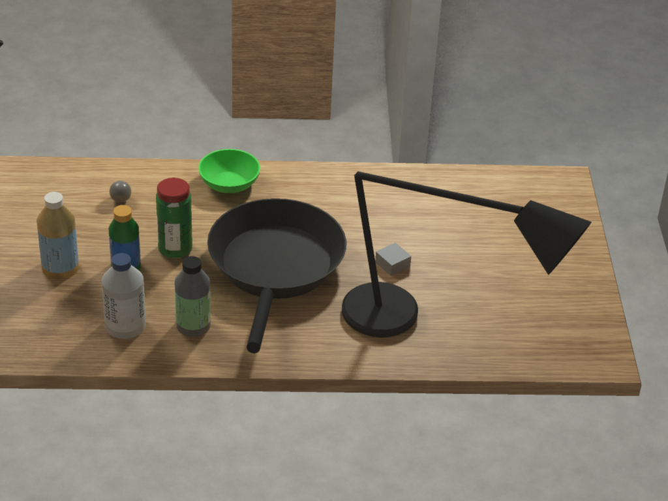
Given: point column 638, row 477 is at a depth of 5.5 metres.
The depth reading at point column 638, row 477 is 5.5 metres.
